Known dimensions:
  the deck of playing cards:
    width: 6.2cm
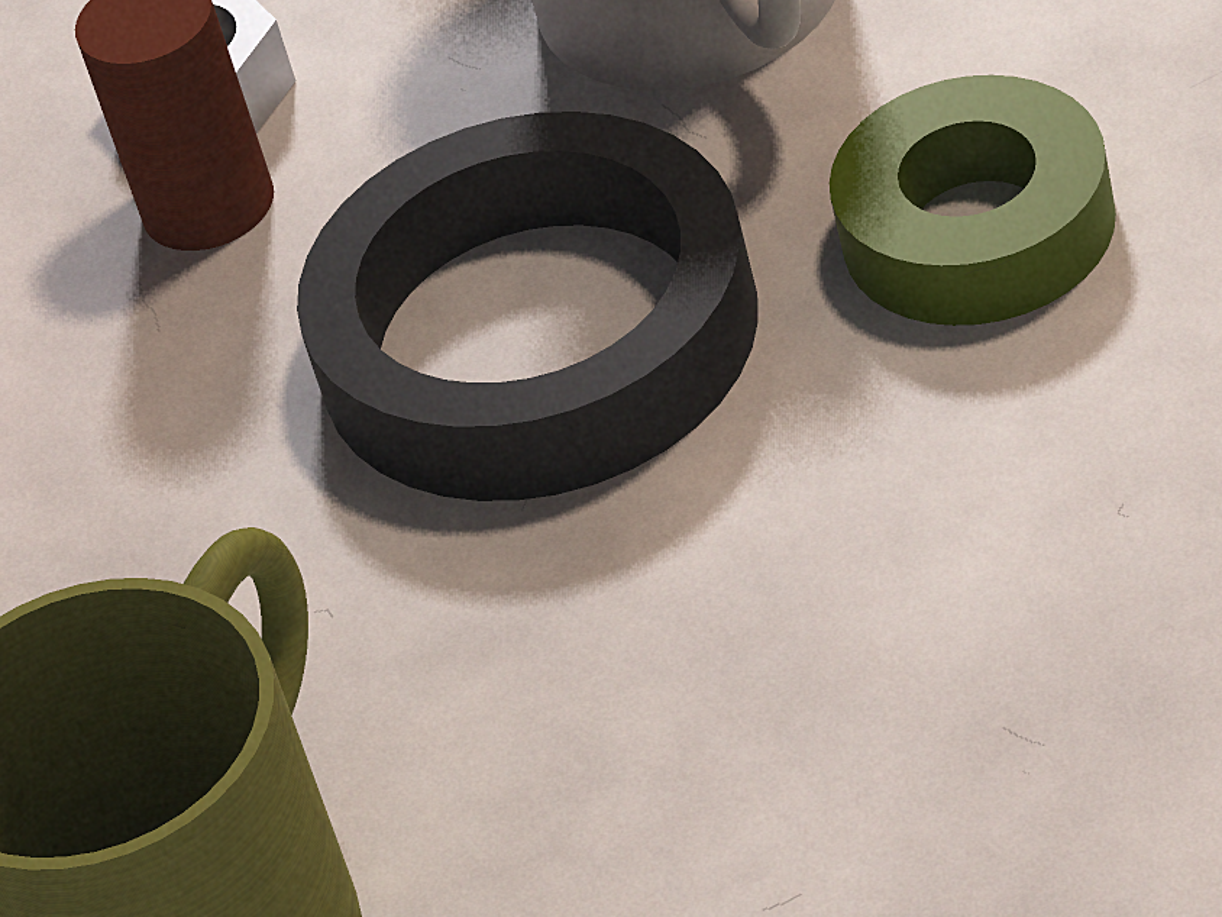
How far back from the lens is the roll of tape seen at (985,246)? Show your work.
Actual size ≈ 6.2 cm
Opposite edges: (838, 223), (1109, 176)
Size in the image = √((1109 - 838)² + (223 - 176)²) = 275 px
Focal length ≈ 4950 px
Depth = focal length · actual size / size in the image = 4950 · 6.2 / 275 = 111.6 cm
